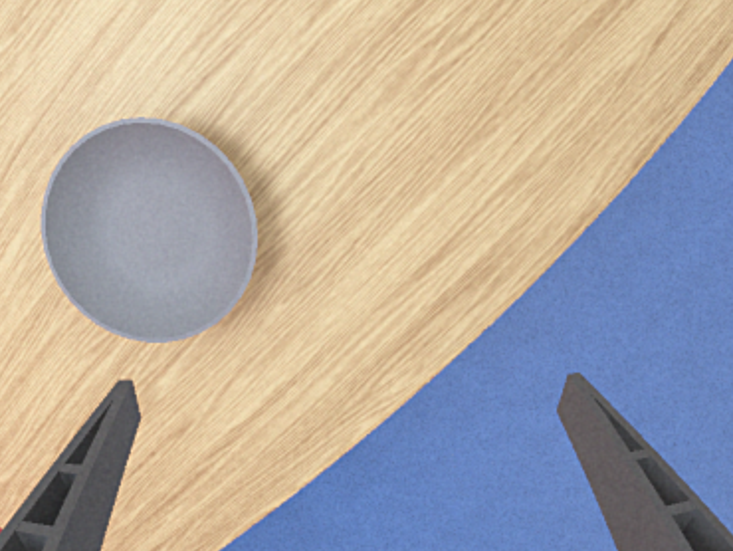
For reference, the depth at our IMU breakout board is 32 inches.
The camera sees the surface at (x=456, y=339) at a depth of 14.1 inches.
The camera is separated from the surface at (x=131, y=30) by 11.3 inches.
